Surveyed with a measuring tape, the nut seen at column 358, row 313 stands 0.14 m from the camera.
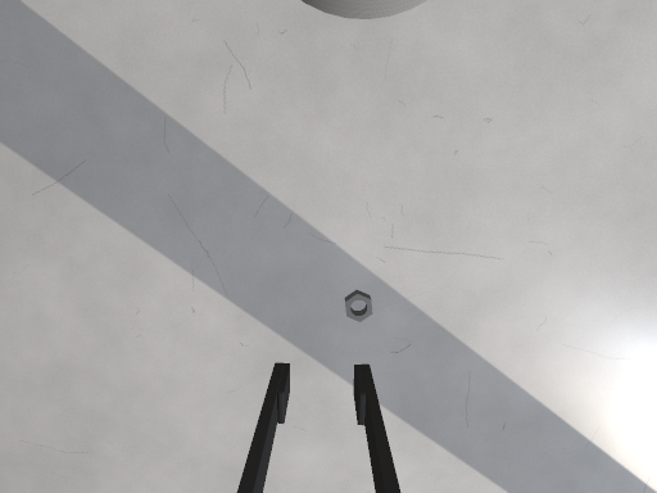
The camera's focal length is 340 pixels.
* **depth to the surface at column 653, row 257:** 0.14 m
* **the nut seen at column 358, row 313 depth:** 0.14 m
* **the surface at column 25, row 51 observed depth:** 0.13 m
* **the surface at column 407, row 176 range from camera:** 0.13 m
